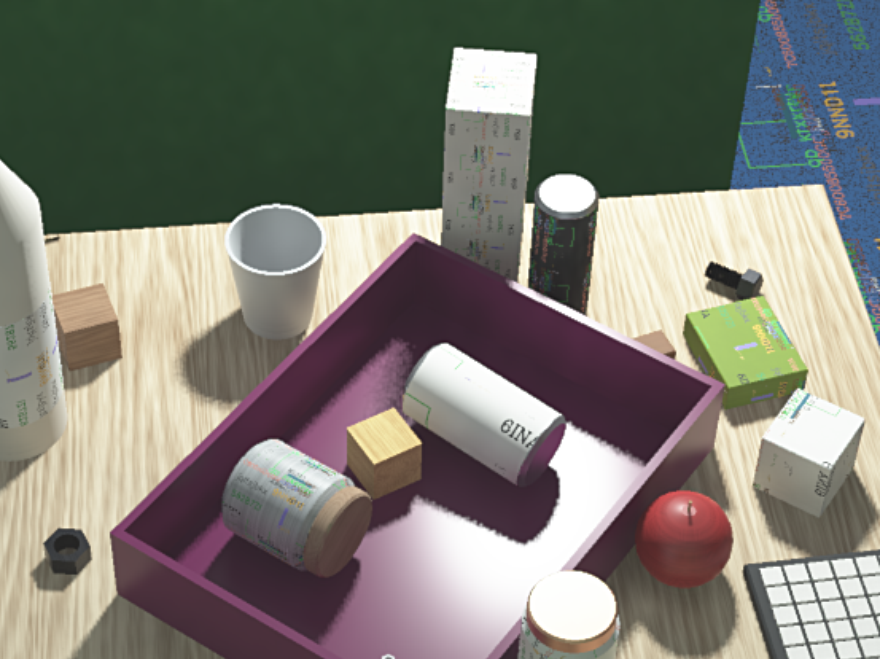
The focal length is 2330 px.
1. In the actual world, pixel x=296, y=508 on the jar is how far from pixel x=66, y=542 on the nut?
20 centimeters.
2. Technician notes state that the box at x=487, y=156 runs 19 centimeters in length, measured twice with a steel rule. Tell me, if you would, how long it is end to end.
19 centimeters.
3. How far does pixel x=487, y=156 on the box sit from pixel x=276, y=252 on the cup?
22 centimeters.
